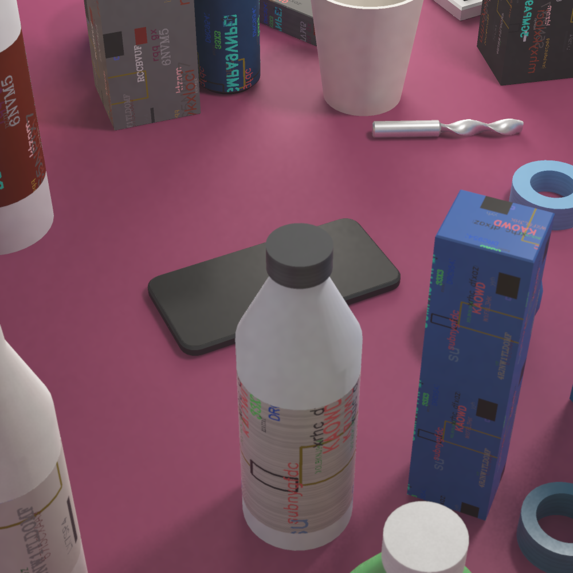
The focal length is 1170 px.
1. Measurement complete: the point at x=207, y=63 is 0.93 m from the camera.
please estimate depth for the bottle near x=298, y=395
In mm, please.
roughly 540 mm
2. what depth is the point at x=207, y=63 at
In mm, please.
930 mm
